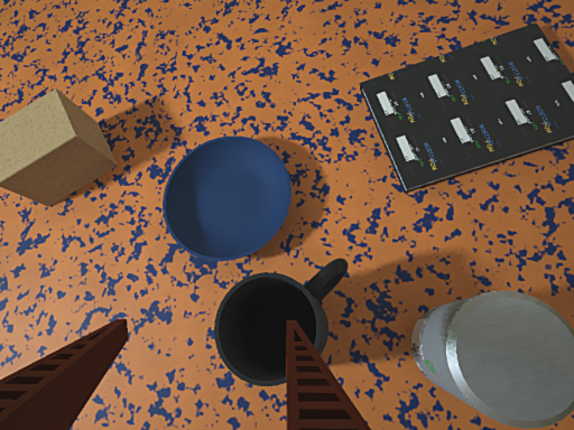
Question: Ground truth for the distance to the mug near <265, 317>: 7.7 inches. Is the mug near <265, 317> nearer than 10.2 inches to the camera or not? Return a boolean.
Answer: true

